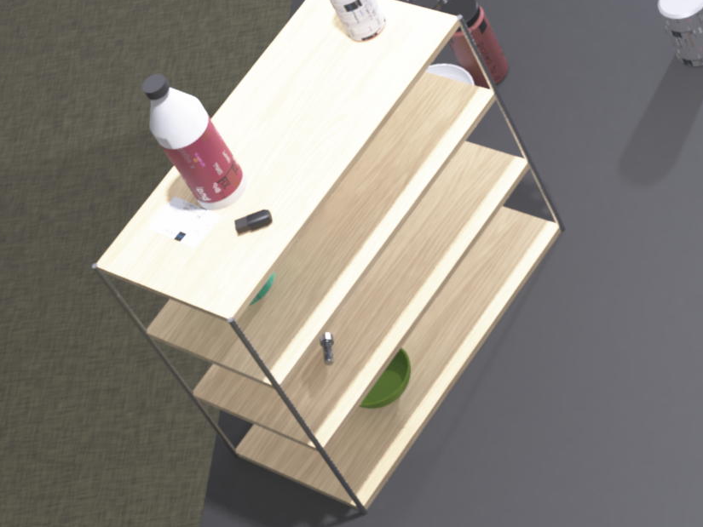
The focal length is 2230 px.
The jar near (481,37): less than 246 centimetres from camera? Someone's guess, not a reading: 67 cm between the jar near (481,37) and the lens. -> no
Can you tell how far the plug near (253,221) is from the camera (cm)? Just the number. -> 271
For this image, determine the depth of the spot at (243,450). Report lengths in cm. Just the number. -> 309
